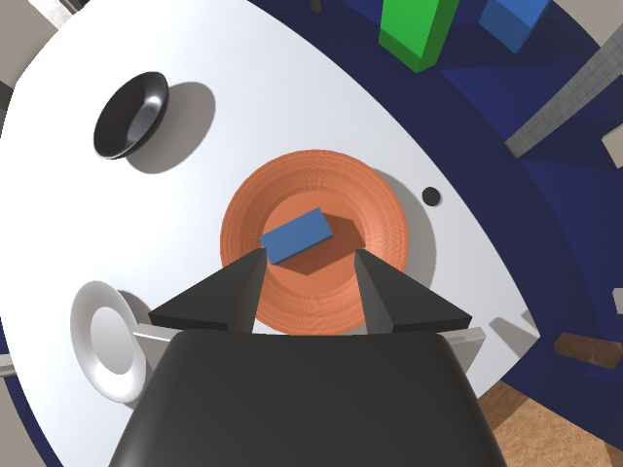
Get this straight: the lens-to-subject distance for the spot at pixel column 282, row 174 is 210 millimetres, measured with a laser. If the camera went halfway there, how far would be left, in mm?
105
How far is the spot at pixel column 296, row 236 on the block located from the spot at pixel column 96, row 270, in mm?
245
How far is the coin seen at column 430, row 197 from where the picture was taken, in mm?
204
